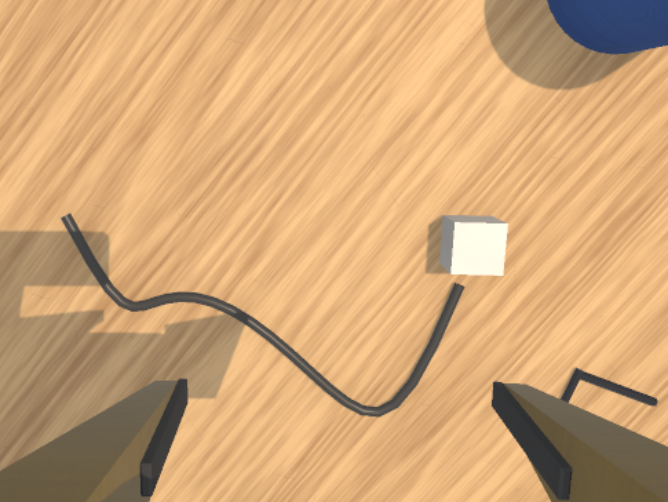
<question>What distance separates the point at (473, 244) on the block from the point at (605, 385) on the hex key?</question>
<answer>119 mm</answer>
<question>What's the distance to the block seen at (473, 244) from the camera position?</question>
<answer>329 mm</answer>
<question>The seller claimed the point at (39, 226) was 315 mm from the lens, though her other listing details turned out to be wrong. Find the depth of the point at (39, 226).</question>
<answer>339 mm</answer>
